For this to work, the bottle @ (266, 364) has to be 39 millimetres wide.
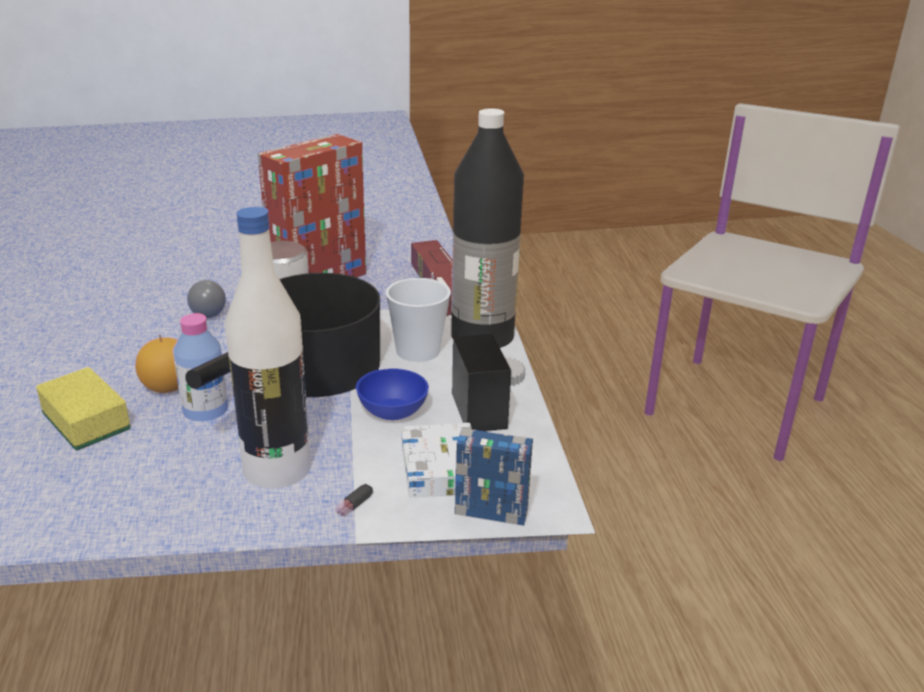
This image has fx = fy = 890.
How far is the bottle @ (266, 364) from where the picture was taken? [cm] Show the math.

Actual size ≈ 7.2 cm
Edges: (229, 351), (301, 343)
Size in pixels = √((301 − 229)² + (351 − 343)²) = 72 px
Distance from the camera = focal length × actual size ÷ size in pixels = 890 × 7.2 ÷ 72 = 89.0 cm
